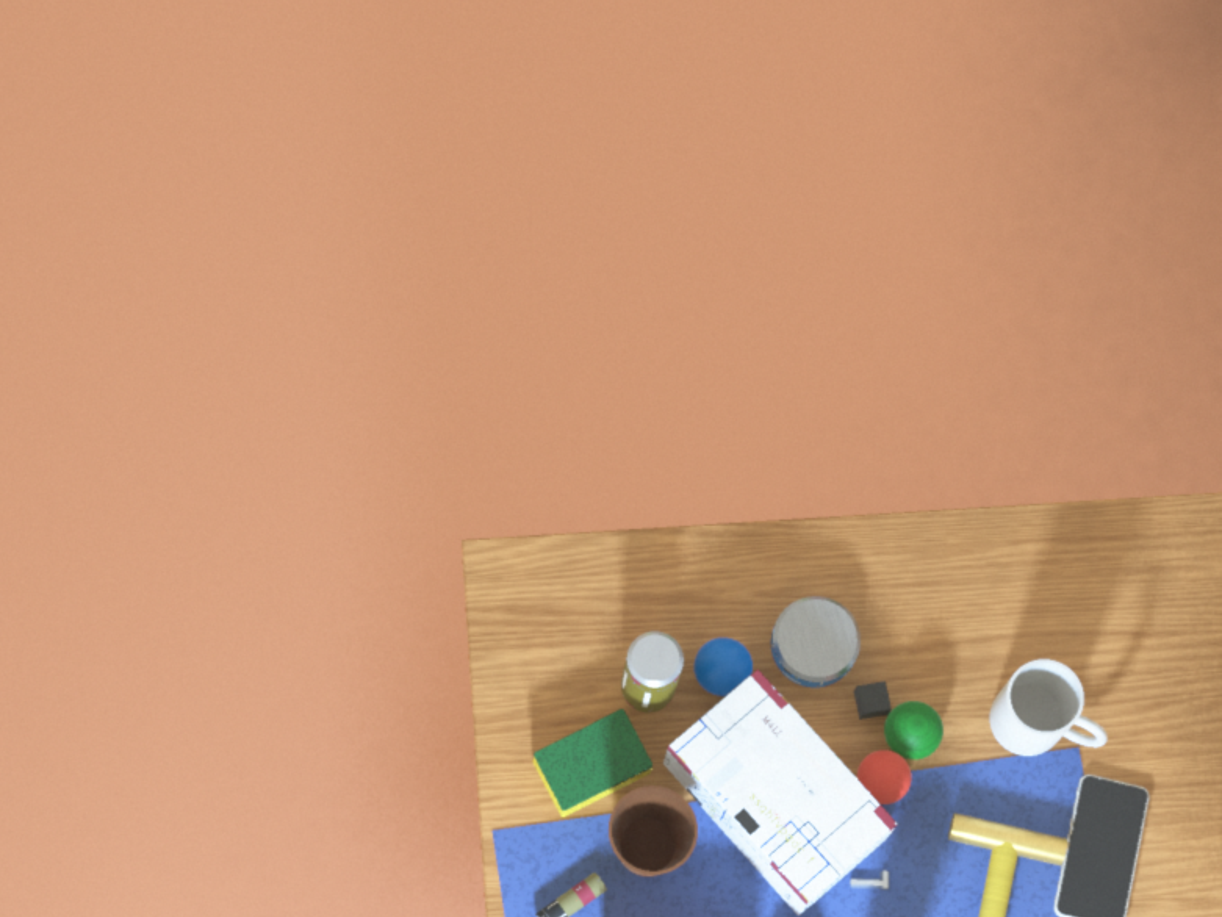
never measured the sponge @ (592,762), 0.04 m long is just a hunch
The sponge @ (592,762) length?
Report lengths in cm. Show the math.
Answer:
Depth ≈ 324.0 cm
Opposite edges: (546, 785), (639, 739)
Span in the image = √((639 − 546)² + (785 − 739)²) = 104 px
Focal length ≈ 3390 px
Real span = depth × span in the image ÷ focal length = 324.0 × 104 ÷ 3390 = 9.9 cm
